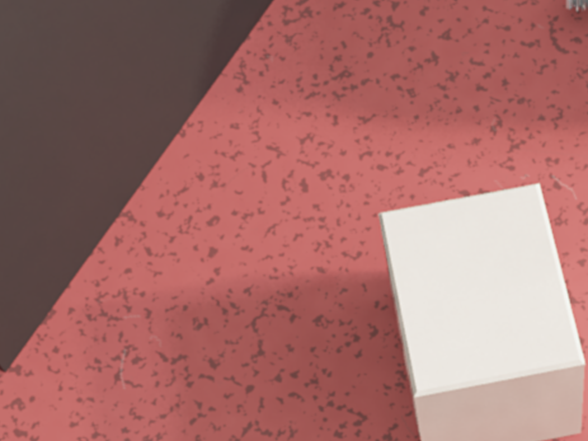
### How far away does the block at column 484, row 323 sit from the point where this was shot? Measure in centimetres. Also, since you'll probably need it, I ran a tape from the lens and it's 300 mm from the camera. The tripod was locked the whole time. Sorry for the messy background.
30

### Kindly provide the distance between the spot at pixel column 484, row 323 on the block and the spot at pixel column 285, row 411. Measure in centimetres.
5.3

